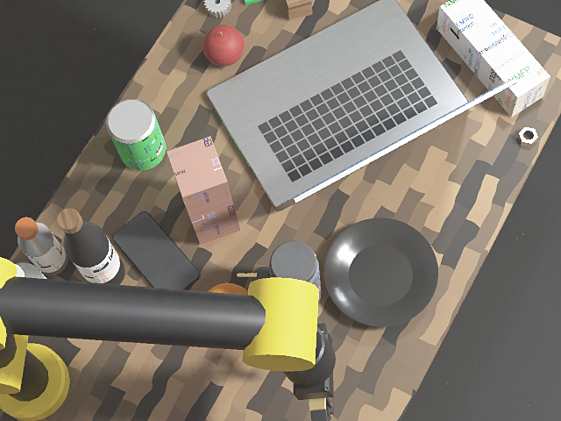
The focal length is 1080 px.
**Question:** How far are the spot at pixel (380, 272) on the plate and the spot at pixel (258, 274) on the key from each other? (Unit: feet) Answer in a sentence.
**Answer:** I'd say 0.6ft.

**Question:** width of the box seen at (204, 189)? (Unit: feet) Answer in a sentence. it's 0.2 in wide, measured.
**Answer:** I think there's been a mix-up: it looks like 0.2ft, not 0.2 in.

